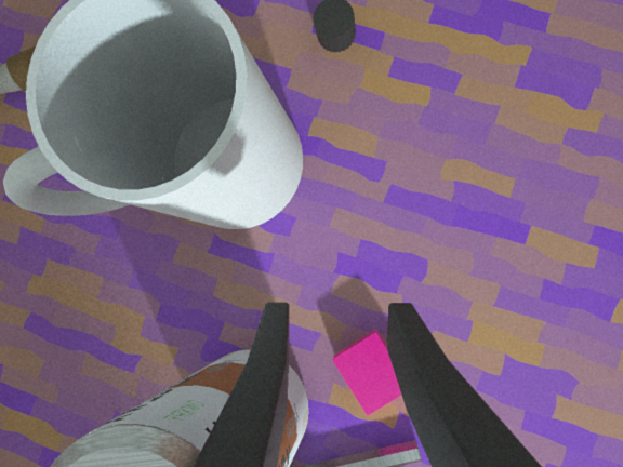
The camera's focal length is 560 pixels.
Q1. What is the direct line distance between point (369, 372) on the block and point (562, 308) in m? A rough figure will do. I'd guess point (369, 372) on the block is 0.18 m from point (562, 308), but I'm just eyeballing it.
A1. 0.09

